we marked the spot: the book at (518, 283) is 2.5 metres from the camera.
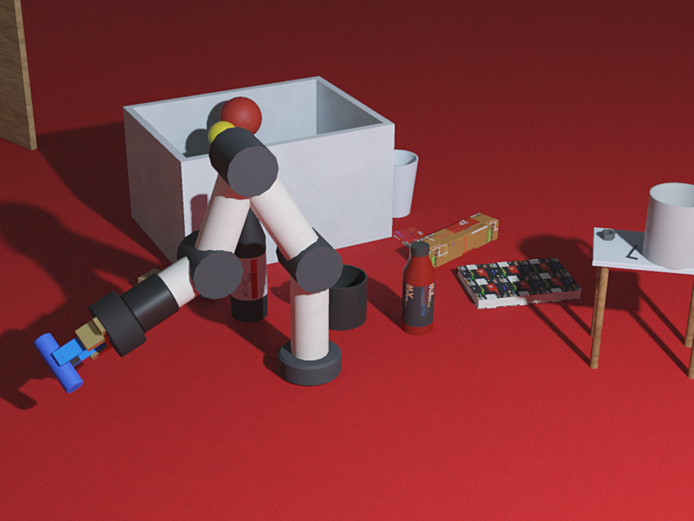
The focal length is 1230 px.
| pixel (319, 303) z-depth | 2.14 metres |
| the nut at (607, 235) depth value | 2.21 metres |
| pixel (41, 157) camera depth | 3.15 metres |
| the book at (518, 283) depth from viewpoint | 2.5 metres |
